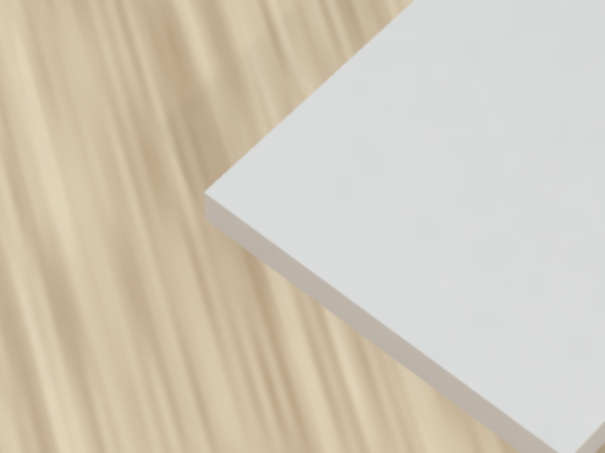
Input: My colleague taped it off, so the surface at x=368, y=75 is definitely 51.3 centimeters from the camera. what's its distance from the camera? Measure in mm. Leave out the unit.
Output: 513
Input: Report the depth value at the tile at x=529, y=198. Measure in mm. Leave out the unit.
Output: 498
